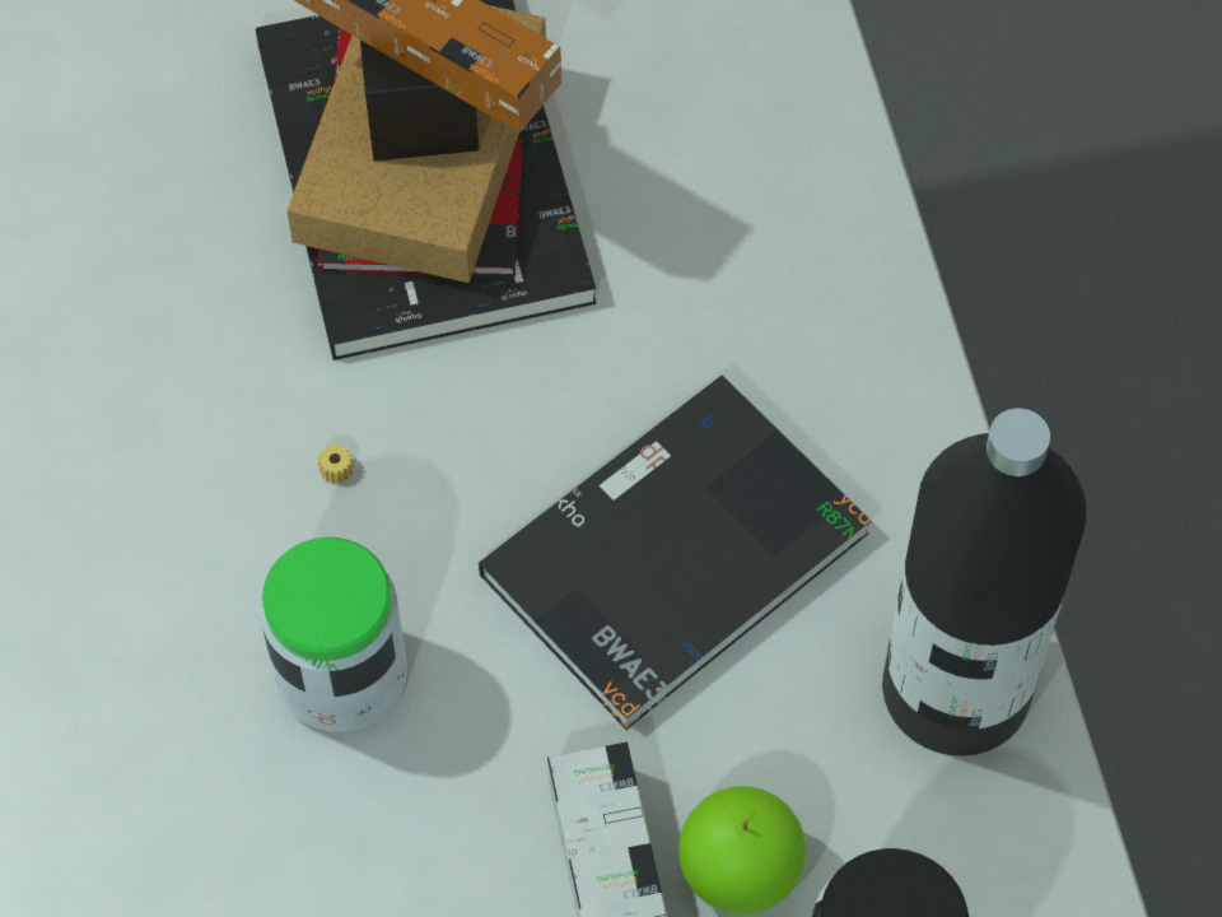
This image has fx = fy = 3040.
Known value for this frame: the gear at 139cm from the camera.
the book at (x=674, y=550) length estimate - 15cm
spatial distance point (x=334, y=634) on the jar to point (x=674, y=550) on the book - 18cm
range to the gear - 139cm
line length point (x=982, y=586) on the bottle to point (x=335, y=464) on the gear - 34cm
